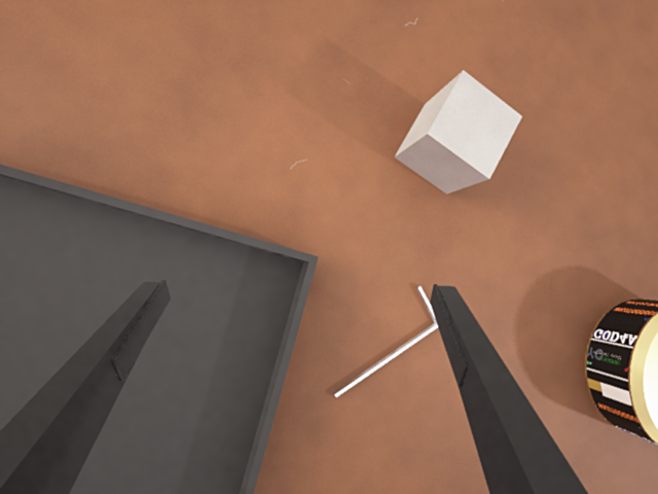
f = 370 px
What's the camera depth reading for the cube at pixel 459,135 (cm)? 17.5 centimeters
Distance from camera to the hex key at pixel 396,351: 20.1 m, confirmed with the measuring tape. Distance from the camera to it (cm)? Roughly 20.1 centimeters. The 20.1 m figure must have the wrong number or unit.
